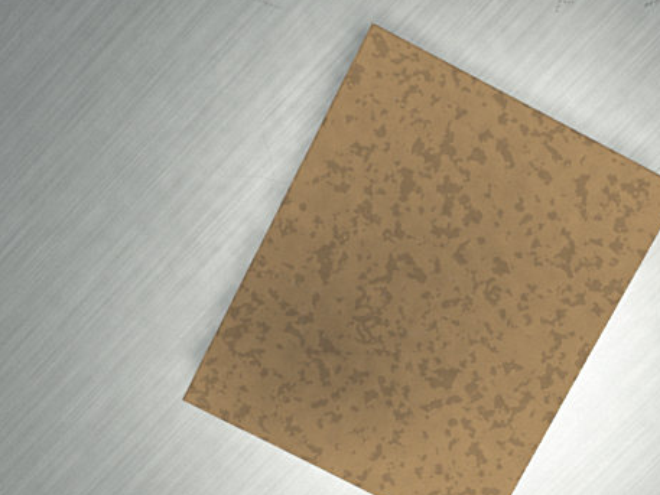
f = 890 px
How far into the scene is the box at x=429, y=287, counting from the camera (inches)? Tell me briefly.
About 10.3 in.
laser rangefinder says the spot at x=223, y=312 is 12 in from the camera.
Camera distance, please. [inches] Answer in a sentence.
That's 12 in.
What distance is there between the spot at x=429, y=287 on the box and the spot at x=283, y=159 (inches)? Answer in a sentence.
I get 2.7 in.
